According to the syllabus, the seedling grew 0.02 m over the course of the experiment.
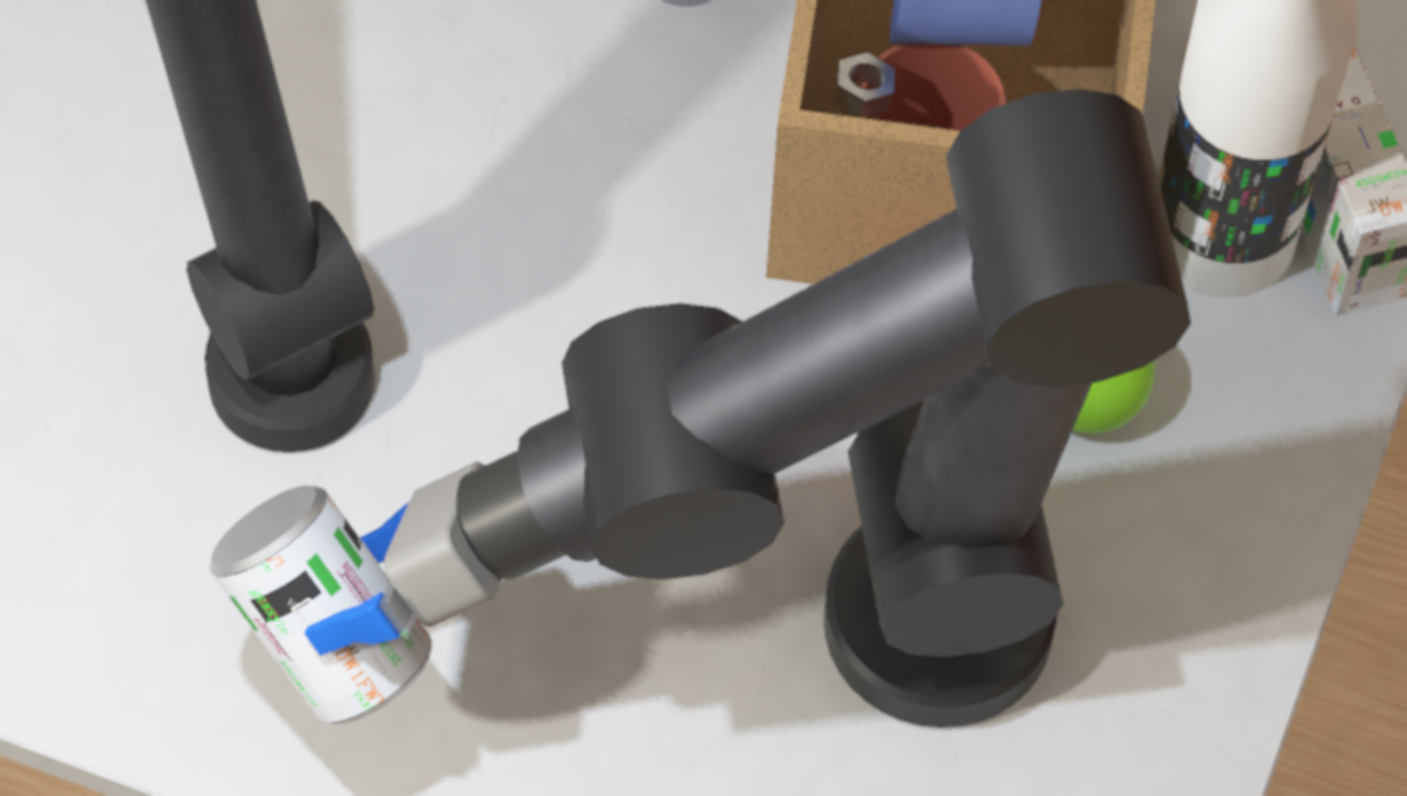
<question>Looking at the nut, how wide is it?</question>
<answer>0.03 m</answer>
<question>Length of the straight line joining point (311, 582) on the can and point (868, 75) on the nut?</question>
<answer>0.48 m</answer>
